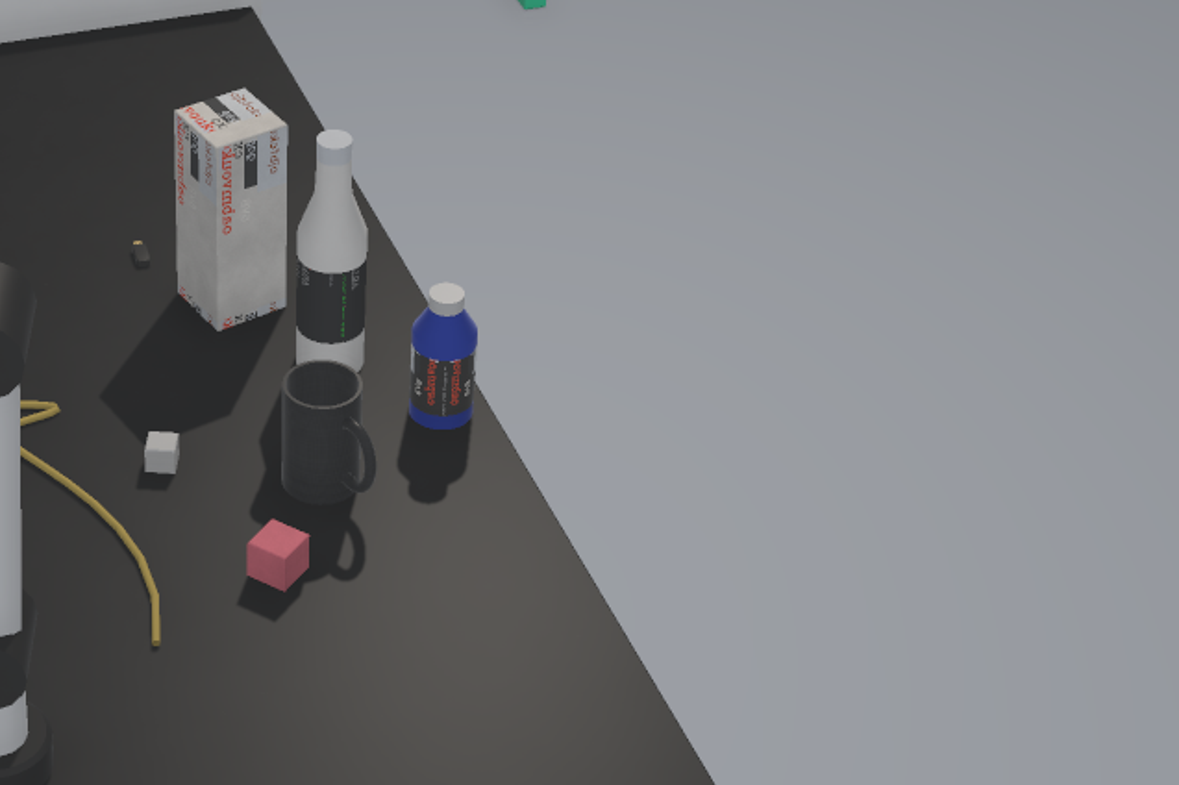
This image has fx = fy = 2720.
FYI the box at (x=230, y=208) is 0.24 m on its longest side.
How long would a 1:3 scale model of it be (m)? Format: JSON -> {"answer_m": 0.08}
